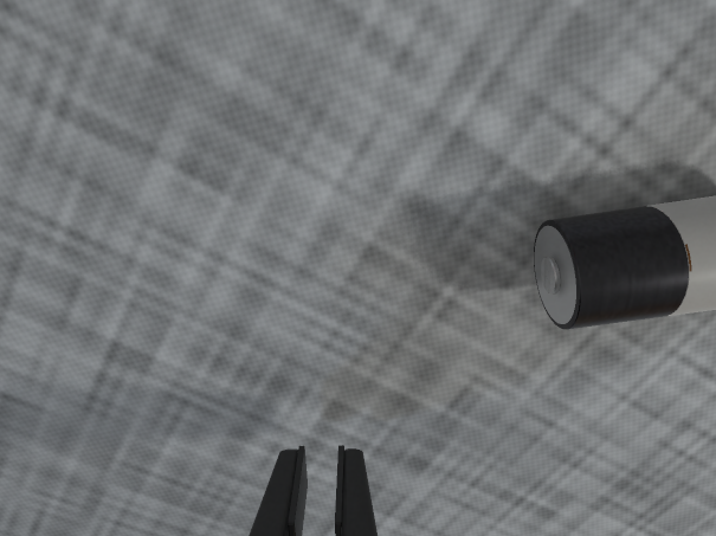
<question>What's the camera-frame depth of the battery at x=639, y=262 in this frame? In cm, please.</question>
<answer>~9 centimetres</answer>
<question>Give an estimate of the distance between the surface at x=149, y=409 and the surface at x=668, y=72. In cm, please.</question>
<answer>~16.3 centimetres</answer>
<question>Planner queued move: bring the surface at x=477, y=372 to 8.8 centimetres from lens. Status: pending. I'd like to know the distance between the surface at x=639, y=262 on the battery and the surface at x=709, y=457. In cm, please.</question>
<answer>~10.7 centimetres</answer>
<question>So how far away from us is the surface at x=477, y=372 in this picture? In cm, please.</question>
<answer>~13.1 centimetres</answer>
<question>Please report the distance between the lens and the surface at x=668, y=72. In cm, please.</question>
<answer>~9.7 centimetres</answer>
